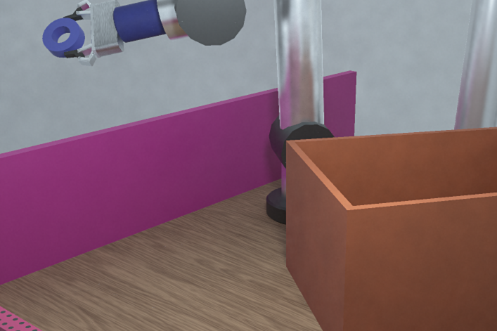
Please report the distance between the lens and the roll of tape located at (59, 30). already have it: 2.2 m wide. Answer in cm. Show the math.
2.2 m can't be right, so I'll go by the picture.
Physical span ≈ 6.4 cm
Edge pixels: (46, 47), (79, 26)
Apparent span = √((79 - 46)² + (47 - 26)²) = 39 px
Focal length ≈ 730 px
Distance from the camera = focal length × physical span / apparent span = 730 × 6.4 / 39 = 119.8 cm
